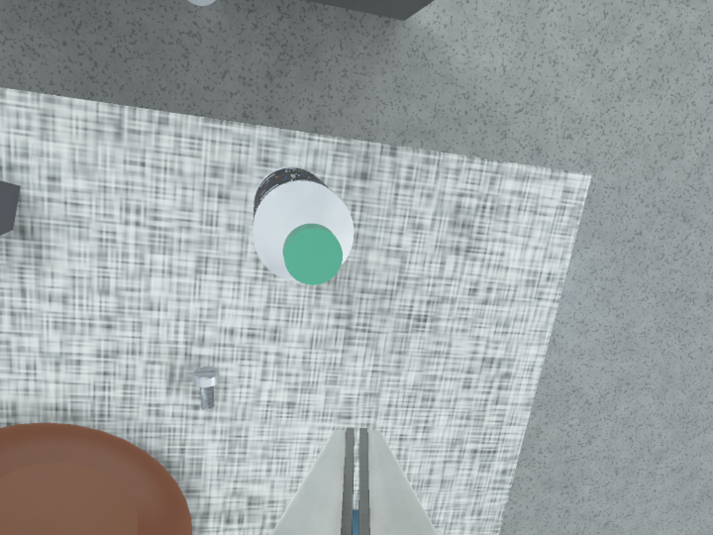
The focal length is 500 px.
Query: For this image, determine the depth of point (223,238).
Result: Looks like 41.9 centimetres.
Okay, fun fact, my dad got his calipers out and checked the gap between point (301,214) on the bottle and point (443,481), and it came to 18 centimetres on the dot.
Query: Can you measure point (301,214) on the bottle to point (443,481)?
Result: Straight line: 18 centimetres.
